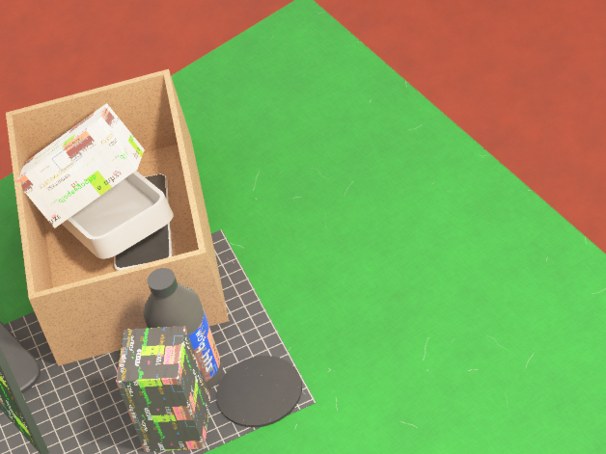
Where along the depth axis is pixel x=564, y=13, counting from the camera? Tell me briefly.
Depth: 3.86 metres.
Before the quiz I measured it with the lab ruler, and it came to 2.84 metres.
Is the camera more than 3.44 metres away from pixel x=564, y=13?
No.
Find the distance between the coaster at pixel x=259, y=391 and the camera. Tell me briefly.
1.78 metres from the camera.
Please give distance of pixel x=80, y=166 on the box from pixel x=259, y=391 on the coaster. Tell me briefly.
0.25 metres
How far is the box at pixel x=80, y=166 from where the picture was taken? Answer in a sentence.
The camera is 1.86 metres from the box at pixel x=80, y=166.
